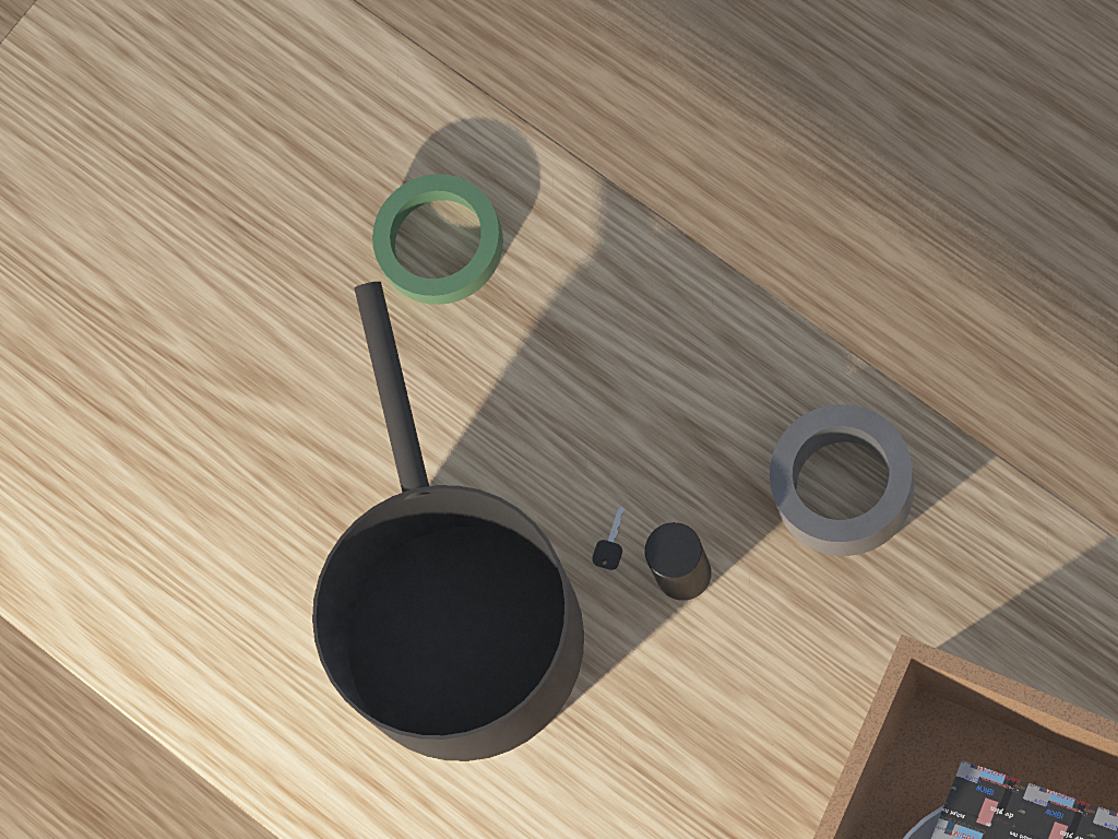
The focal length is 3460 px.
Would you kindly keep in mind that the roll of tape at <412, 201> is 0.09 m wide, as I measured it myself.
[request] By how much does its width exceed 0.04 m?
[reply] Going by the figure you gave, it's 0.05 m.
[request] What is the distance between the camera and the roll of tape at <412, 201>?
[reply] It's 2.49 m away.
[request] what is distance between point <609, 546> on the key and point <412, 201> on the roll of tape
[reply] It comes to 0.29 m.
